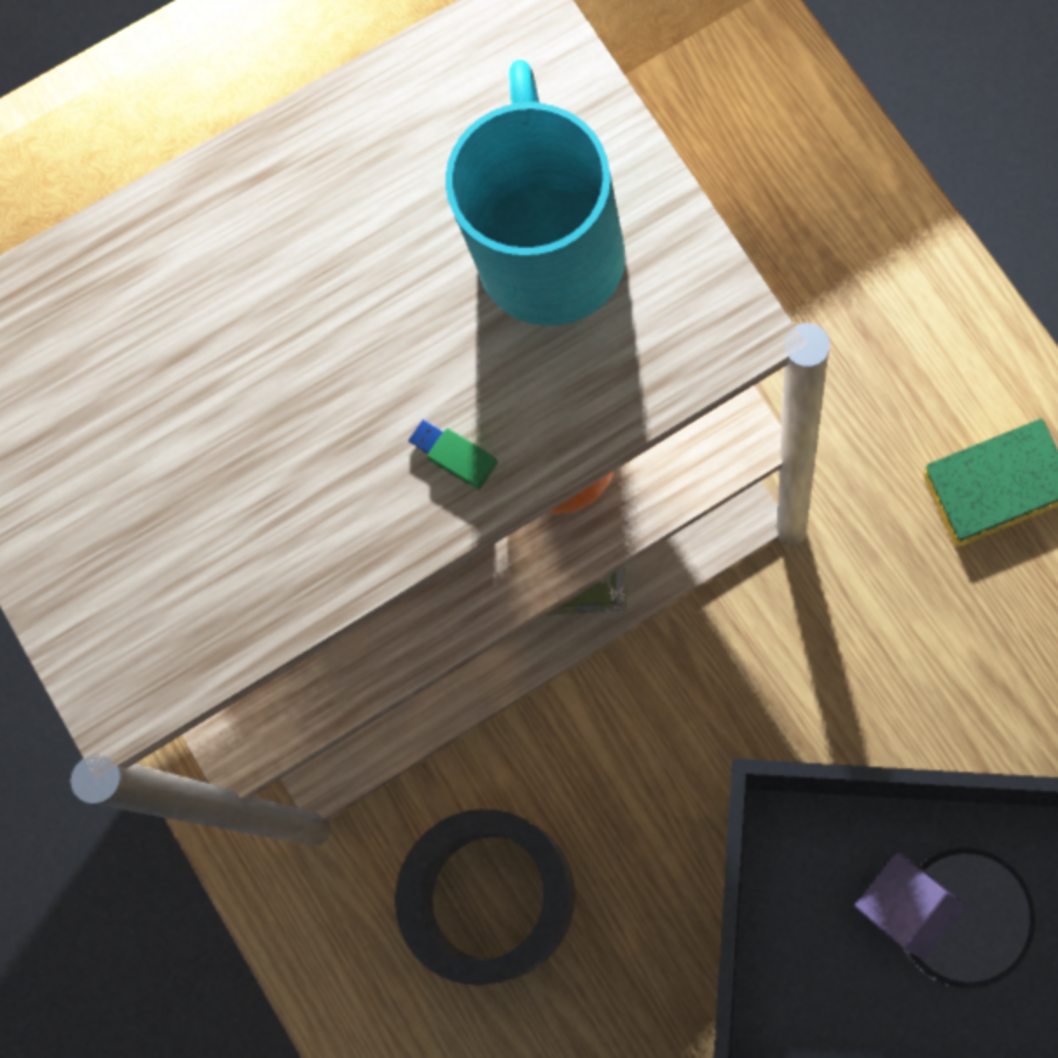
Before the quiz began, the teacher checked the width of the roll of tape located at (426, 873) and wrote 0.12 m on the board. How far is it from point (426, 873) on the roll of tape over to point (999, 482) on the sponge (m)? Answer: Straight line: 0.49 m.
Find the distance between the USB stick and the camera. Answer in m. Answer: The camera is 0.859 m from the USB stick.
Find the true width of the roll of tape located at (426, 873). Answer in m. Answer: 0.12 m
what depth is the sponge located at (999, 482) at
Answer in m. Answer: The depth is 1.277 m.
